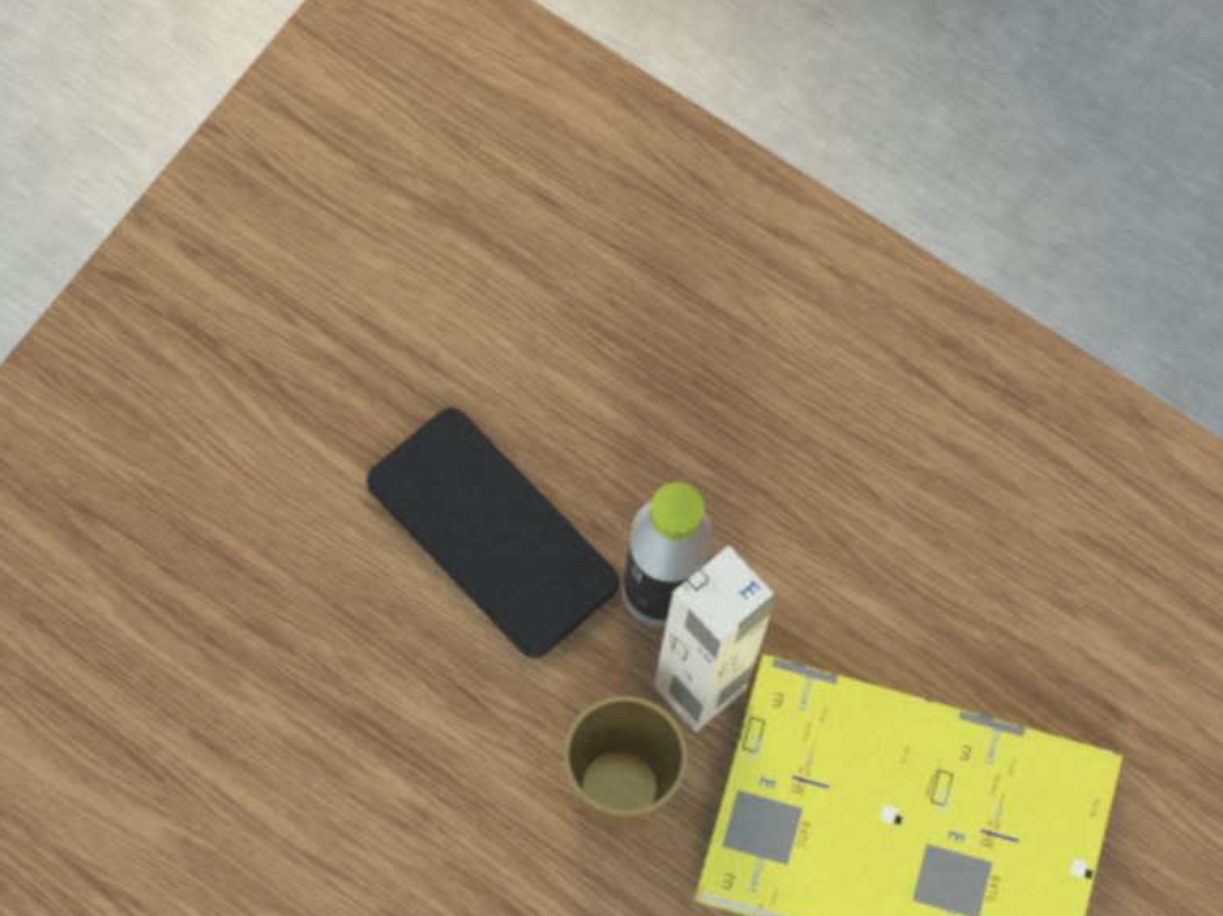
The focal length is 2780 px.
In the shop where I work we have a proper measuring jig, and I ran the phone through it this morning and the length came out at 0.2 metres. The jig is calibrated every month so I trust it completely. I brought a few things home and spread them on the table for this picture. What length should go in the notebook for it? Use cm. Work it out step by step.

True size ≈ 20.0 cm (your figure)
No estimate is needed, so the answer is 20.0 cm.
